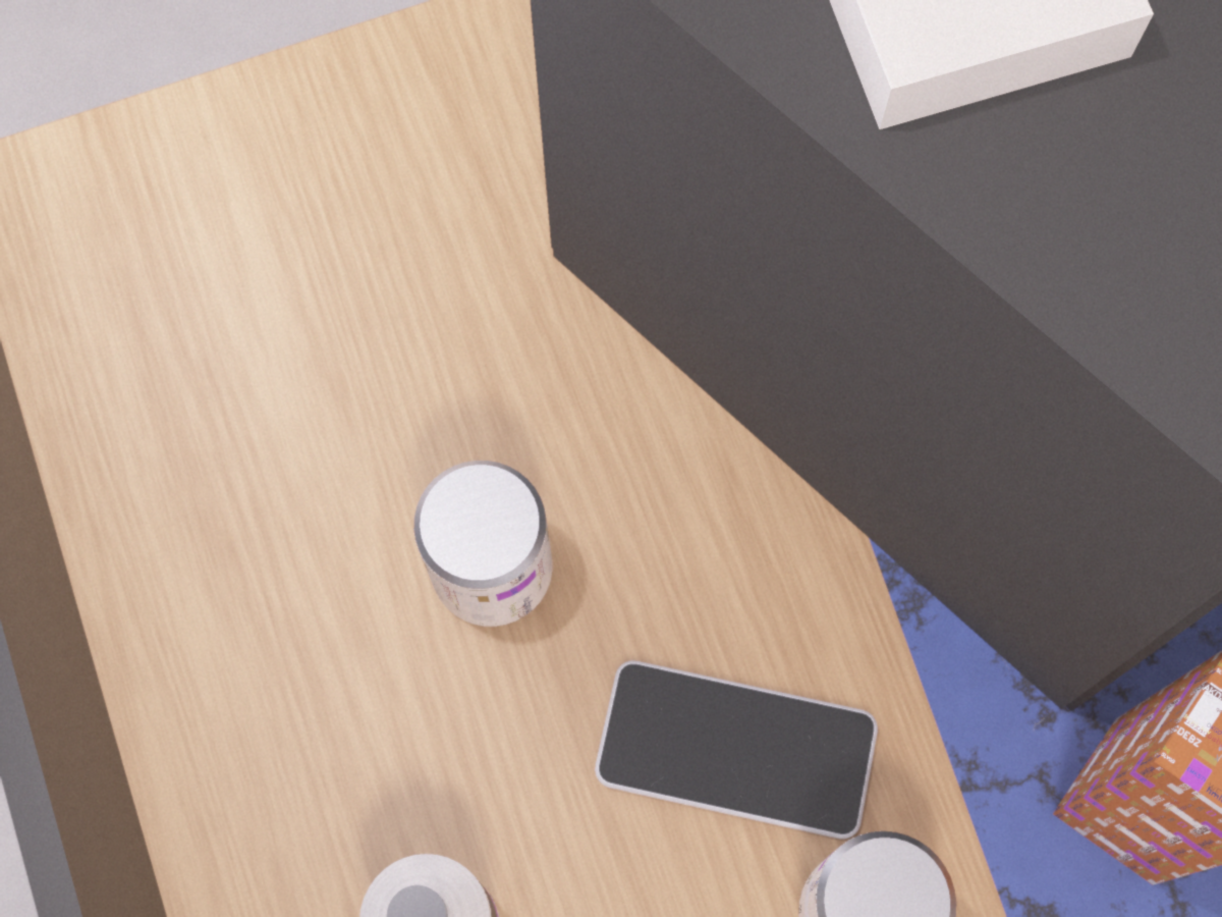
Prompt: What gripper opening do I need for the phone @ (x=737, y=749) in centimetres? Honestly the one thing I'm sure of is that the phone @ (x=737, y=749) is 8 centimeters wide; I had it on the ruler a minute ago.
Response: 8 cm.

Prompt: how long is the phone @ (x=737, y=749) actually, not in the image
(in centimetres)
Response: Approx. 16.5 cm.

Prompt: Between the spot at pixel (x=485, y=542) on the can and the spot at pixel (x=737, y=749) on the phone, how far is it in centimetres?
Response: Approx. 21.3 cm.

